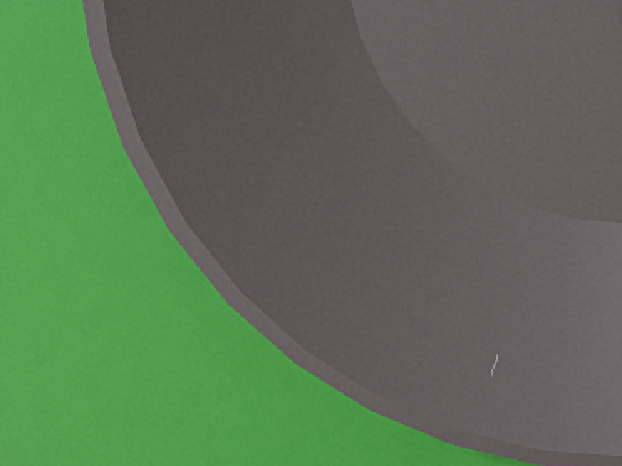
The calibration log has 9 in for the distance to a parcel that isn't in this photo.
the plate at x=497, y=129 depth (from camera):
9 in
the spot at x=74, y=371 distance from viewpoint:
10 in
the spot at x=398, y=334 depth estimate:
8 in
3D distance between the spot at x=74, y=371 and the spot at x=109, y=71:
3 in
